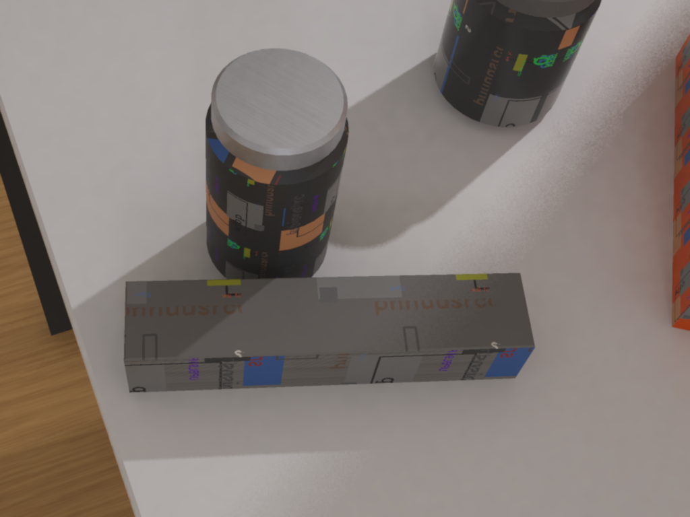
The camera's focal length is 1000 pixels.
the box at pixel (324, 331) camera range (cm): 47.1
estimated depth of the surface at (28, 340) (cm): 133.9
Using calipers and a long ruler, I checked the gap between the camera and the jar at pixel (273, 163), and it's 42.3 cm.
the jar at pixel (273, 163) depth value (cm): 42.3
